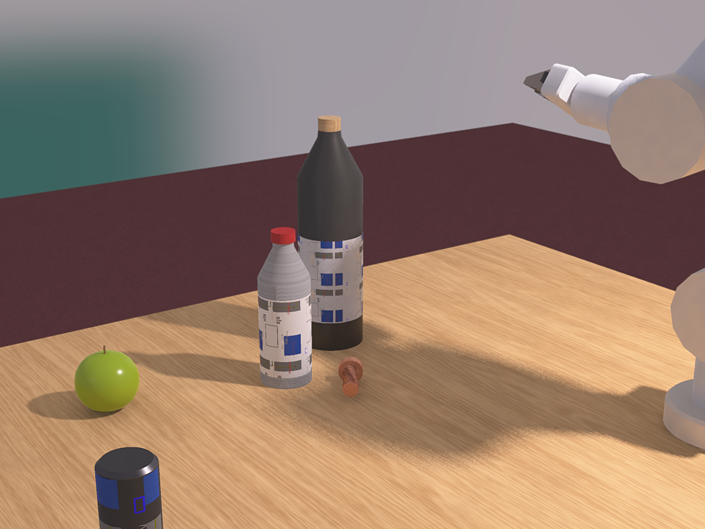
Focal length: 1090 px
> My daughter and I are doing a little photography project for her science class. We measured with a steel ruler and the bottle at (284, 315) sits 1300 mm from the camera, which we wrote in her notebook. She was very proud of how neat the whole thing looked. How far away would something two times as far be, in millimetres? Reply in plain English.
That comes to 2600 mm.
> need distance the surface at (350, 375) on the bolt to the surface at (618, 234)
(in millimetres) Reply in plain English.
In the real scene, the surface at (350, 375) on the bolt and the surface at (618, 234) are separated by 3650 mm, point to point.
